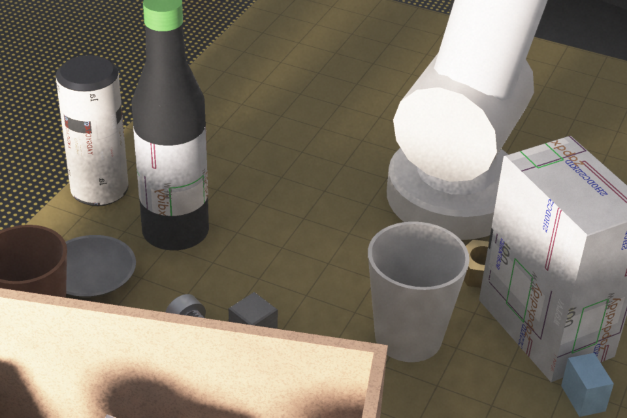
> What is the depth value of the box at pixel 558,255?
86 cm
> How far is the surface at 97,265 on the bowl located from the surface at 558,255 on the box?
39 cm
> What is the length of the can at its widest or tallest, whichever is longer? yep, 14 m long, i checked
14 m can't be right. It looks like about 14 cm.
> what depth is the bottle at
95 cm
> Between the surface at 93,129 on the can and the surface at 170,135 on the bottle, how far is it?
10 cm
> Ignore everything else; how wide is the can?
5 cm
